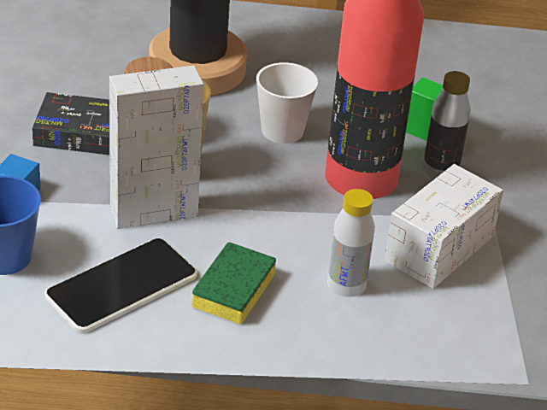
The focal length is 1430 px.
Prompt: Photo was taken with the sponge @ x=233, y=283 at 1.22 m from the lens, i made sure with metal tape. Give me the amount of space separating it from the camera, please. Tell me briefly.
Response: 1.22 m.

